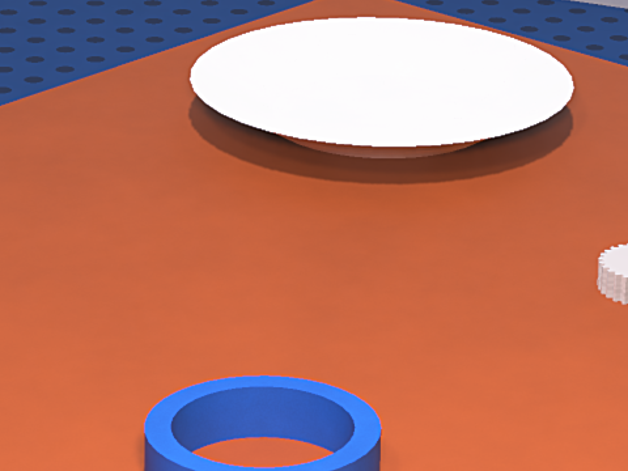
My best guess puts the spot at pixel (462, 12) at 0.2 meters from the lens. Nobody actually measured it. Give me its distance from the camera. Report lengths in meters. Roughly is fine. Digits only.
3.9

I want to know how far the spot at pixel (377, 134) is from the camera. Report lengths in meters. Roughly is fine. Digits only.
1.6

